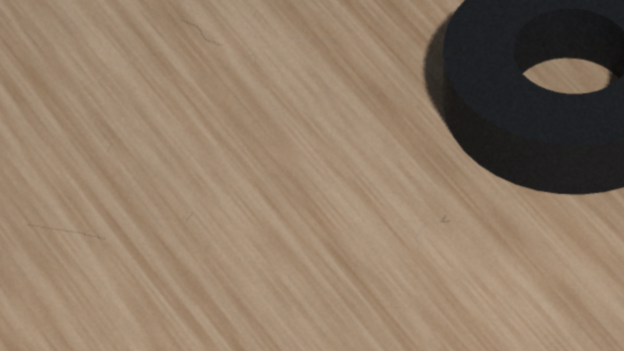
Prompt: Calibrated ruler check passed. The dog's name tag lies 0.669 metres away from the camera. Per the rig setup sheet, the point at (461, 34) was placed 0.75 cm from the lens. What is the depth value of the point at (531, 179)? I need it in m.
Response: 0.732 metres.

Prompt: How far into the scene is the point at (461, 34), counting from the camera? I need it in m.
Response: I think there's been a mix-up: it looks like 0.747 metres, not 0.75 cm.

